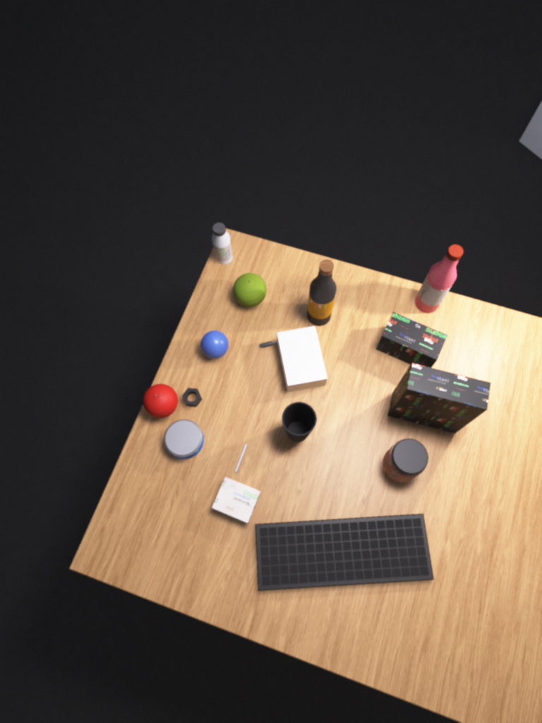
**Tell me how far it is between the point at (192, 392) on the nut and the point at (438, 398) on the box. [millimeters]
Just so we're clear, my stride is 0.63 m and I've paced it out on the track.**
Approx. 546 mm

